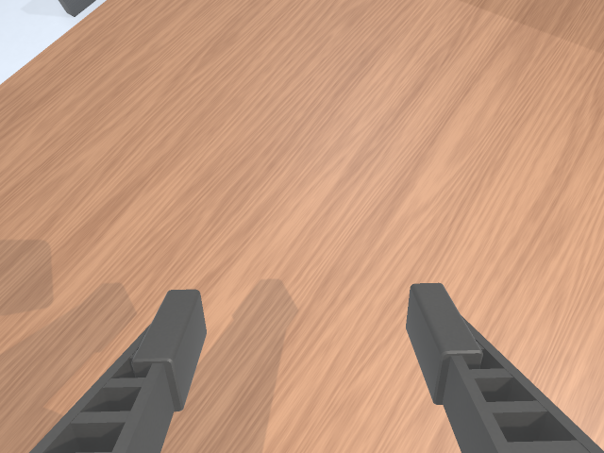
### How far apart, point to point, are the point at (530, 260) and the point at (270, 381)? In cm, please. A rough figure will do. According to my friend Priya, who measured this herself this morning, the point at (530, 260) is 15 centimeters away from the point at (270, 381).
15 centimeters

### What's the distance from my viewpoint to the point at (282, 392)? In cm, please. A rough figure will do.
~19 centimeters

